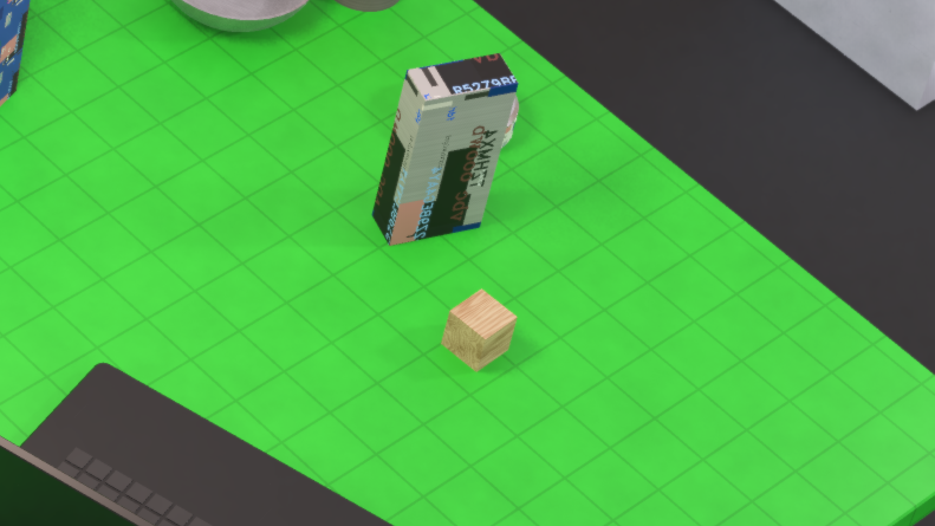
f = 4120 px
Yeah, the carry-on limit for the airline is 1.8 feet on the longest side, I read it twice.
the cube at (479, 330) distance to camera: 11.2 feet.
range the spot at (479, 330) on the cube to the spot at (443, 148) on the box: 0.5 feet.
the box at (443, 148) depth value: 11.3 feet.
